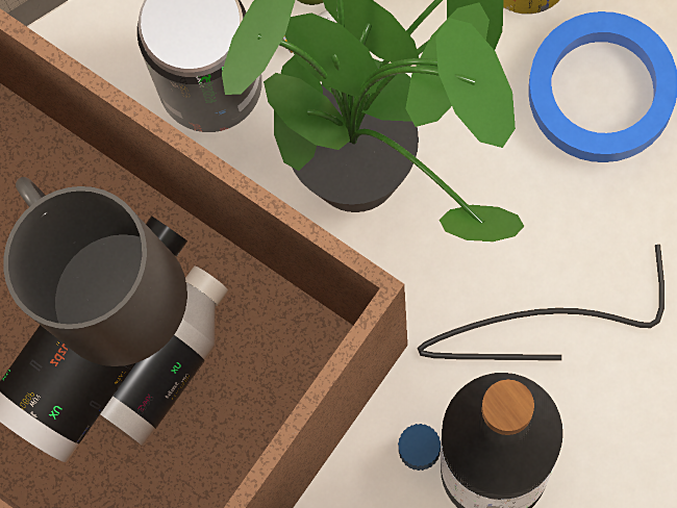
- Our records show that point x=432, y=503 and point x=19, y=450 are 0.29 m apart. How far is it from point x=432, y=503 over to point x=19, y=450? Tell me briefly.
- I get 0.29 m.
